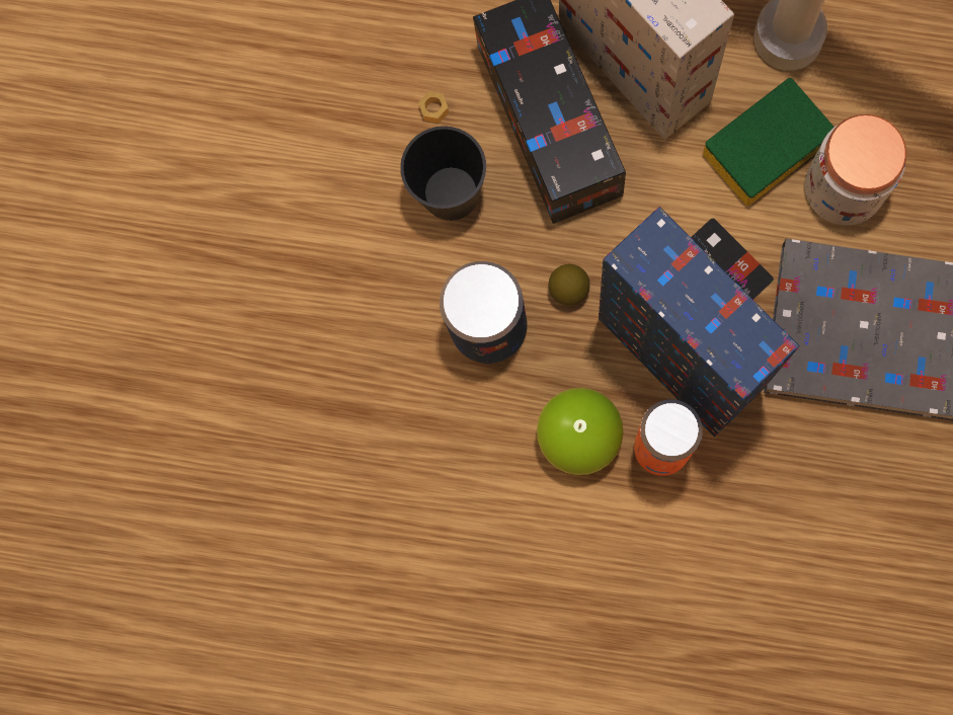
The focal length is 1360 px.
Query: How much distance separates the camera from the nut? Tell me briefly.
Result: Roughly 133.6 cm.
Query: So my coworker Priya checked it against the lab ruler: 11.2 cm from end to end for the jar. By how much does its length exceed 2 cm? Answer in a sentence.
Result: That comes to 9.2 cm.
